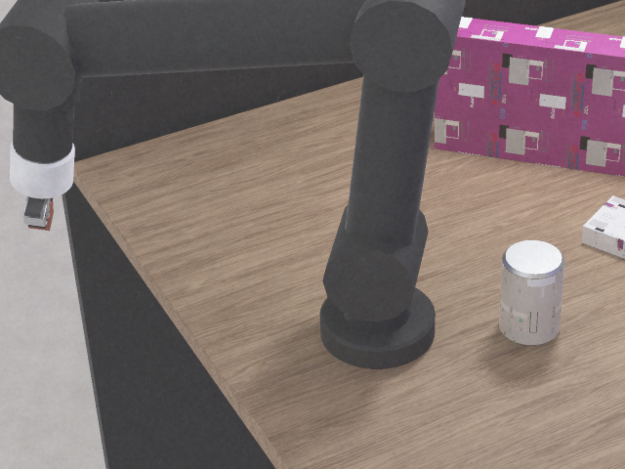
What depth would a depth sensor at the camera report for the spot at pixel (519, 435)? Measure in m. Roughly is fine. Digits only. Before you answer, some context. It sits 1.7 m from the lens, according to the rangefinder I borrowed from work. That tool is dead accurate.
1.7

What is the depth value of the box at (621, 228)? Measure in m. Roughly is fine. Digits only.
2

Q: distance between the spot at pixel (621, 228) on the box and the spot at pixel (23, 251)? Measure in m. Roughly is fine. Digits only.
1.9

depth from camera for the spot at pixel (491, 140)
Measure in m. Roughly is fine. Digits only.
2.1

